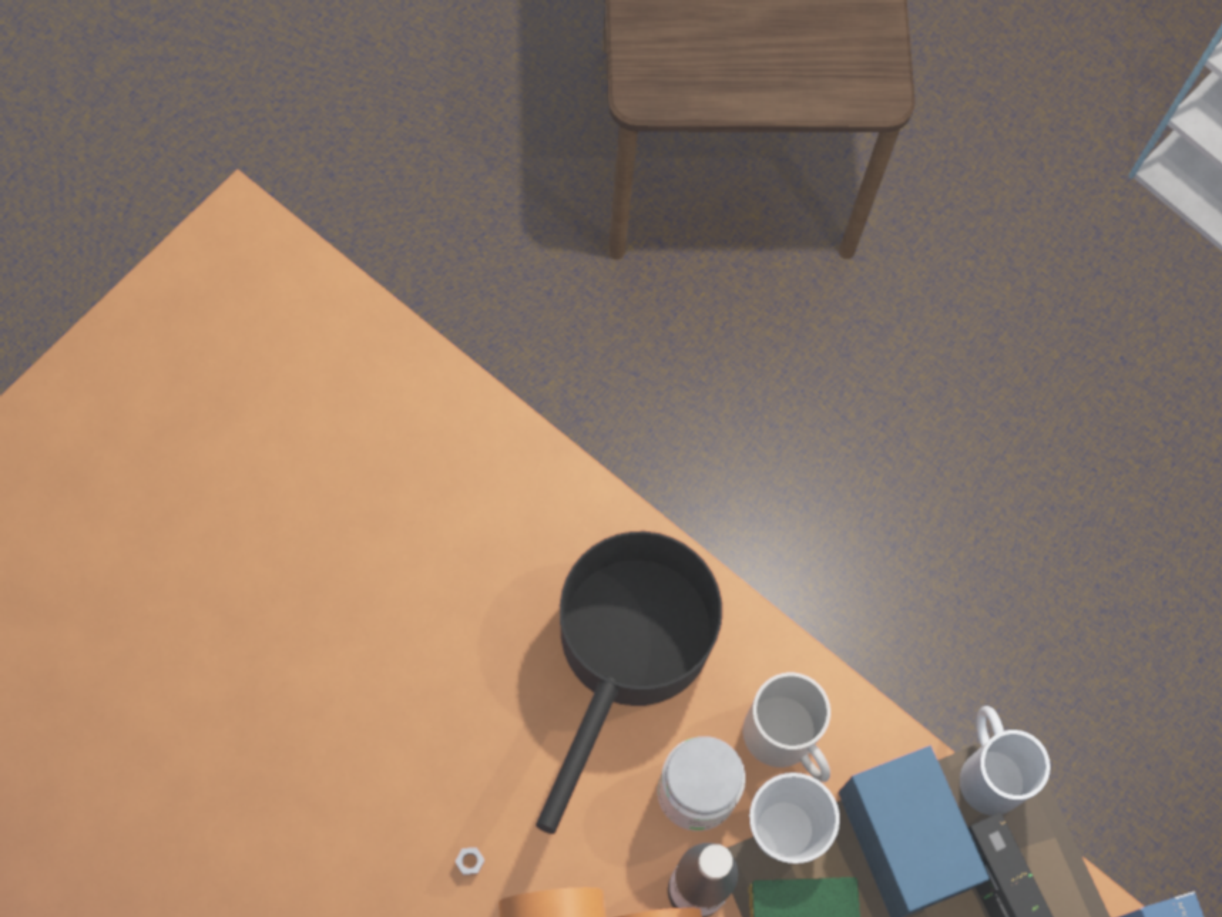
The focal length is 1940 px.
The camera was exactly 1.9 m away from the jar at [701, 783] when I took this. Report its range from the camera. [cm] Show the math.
Depth ≈ 190.0 cm (as stated)
No estimate is needed, so the answer is 190.0 cm.
